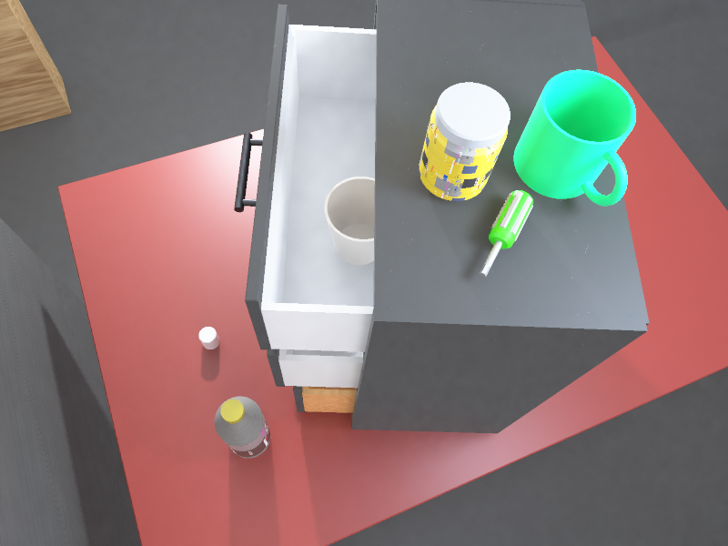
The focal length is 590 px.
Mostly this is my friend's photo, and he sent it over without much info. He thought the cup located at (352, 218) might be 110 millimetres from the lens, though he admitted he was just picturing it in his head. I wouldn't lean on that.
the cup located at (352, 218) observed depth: 738 millimetres.
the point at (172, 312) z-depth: 1056 millimetres.
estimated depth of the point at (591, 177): 566 millimetres.
